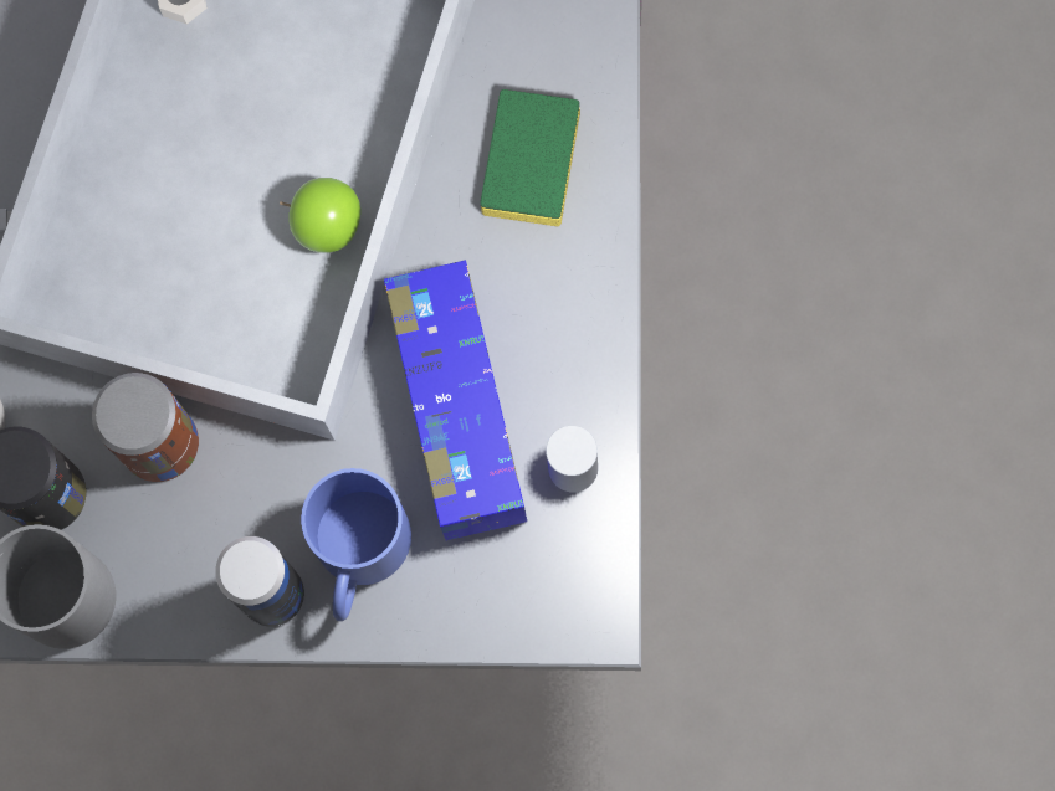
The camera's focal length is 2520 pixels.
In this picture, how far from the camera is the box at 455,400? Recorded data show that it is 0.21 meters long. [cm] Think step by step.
Physical size = 21.0 cm, as given
Edge pixels: (424, 269), (485, 530)
Size in the image = √((485 − 424)² + (530 − 269)²) = 268 px
Distance from the camera = focal length × physical size / size in the image = 2520 × 21.0 / 268 = 197.5 cm
